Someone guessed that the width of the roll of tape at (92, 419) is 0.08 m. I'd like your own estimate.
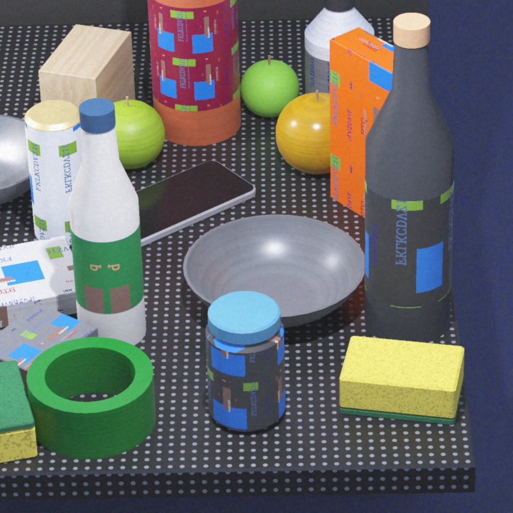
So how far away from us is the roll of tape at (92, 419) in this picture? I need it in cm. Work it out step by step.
Actual size ≈ 10.3 cm
Edge pixels: (29, 401), (154, 394)
Size in the image = √((154 - 29)² + (401 - 394)²) = 125 px
Focal length ≈ 2370 px
Depth = focal length × actual size / size in the image = 2370 × 10.3 / 125 = 195.3 cm
